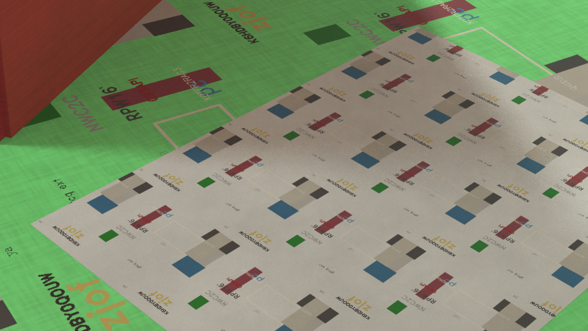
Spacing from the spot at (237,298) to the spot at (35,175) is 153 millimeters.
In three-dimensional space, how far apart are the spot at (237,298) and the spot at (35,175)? I get 153 millimeters.
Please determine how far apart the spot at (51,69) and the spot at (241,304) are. Straight line: 220 millimeters.
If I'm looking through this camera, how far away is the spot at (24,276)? The depth is 572 millimeters.
